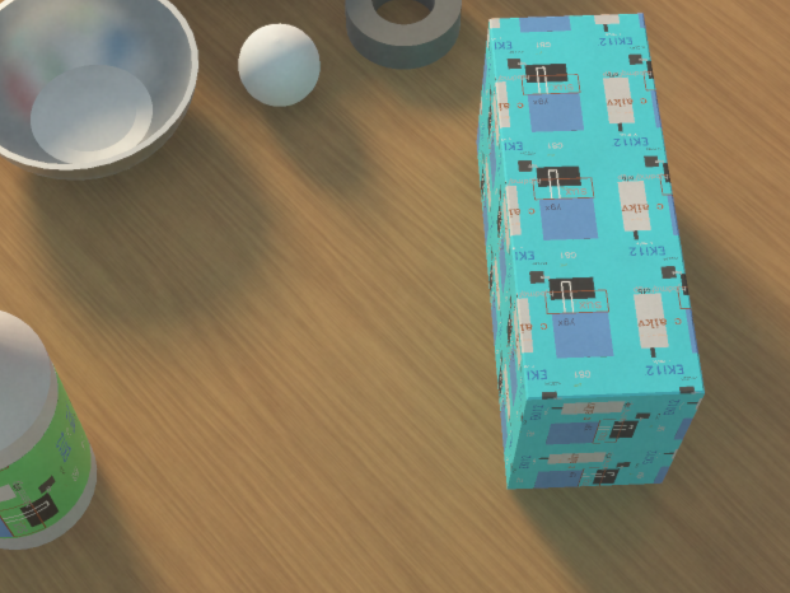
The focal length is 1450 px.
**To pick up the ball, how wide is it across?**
39 millimeters

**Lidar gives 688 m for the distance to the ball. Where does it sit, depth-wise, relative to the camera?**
It looks closer to 688 millimeters, so I'd double-check that 688 m.

